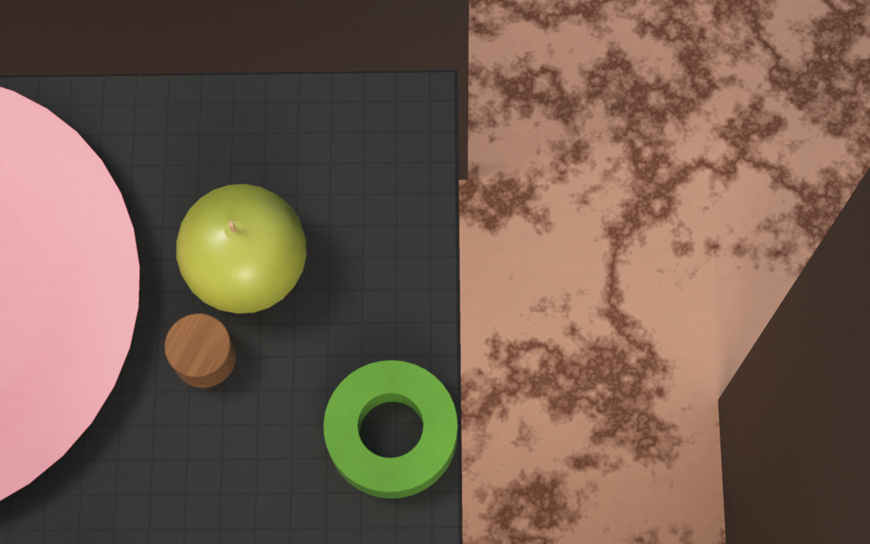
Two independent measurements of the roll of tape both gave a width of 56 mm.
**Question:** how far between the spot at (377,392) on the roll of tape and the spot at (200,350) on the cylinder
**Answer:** 77 mm

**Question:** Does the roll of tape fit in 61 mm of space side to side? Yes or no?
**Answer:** Yes

